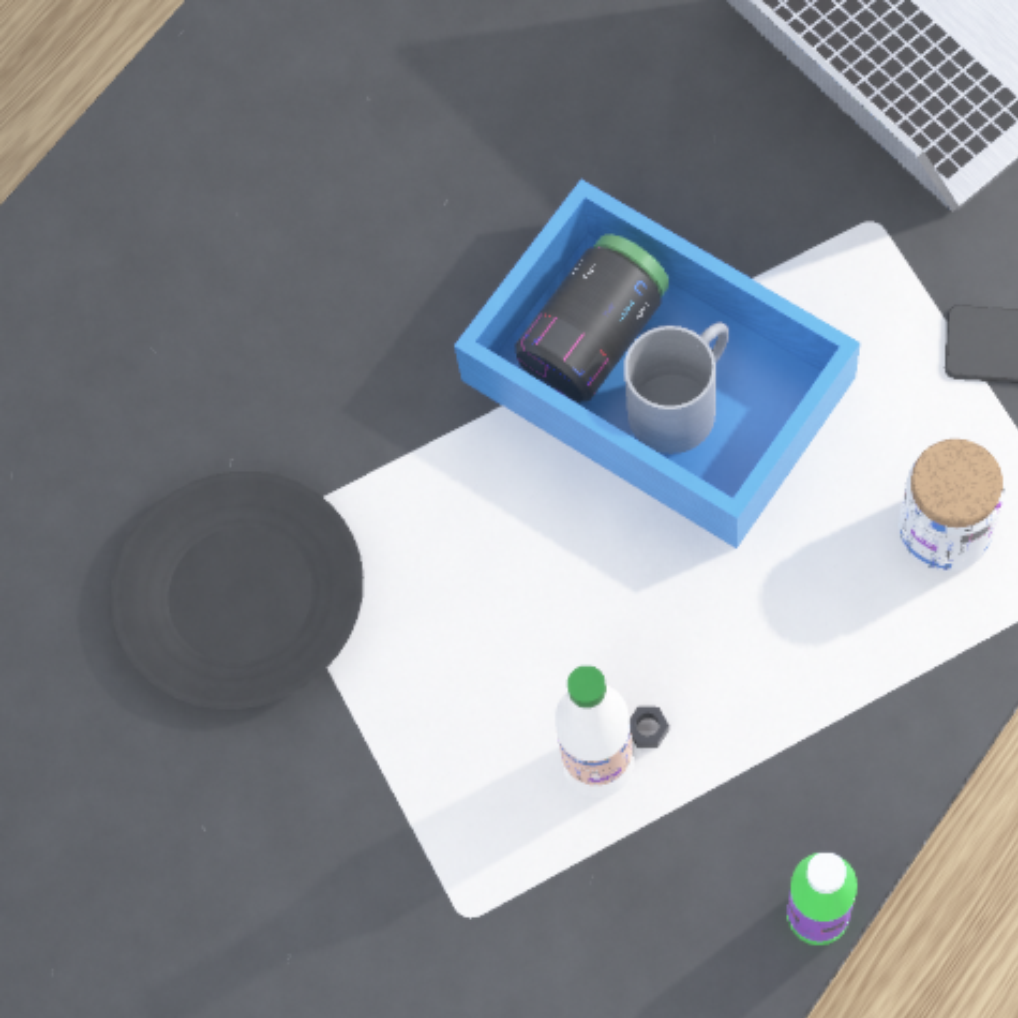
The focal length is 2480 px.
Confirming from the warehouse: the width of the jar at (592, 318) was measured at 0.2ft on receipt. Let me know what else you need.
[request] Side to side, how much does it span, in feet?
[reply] 0.2ft
